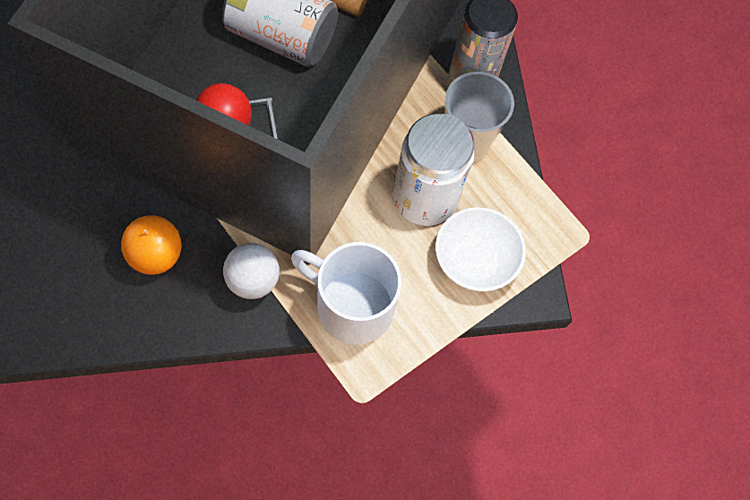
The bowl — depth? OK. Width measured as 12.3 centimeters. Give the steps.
Physical span ≈ 12.3 cm (from the question)
Edges: (436, 249), (525, 249)
Apparent span = 525 - 436 = 89 px
Focal length ≈ 920 px
Depth = focal length * physical span / apparent span = 920 * 12.3 / 89 = 127.1 cm
